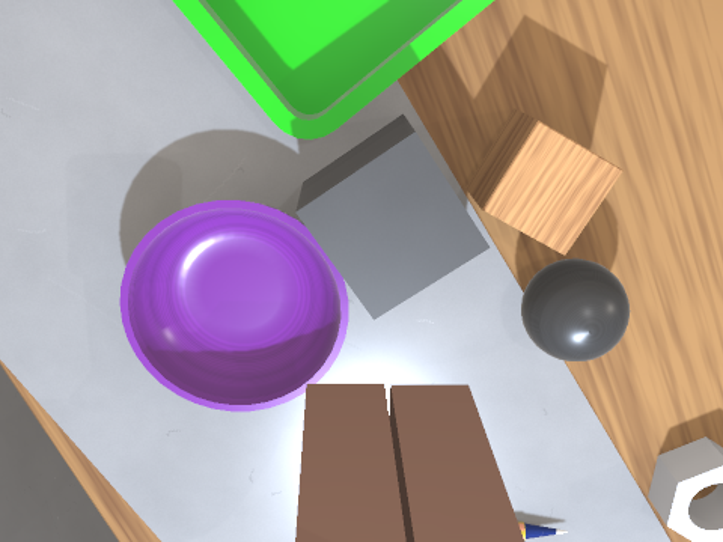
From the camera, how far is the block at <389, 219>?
23.3 cm
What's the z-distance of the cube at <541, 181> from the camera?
24.3 cm
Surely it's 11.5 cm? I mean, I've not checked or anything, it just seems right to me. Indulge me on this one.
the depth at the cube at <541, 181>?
24.3 cm
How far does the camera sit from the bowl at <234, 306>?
28.8 cm
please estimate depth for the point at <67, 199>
27.5 cm
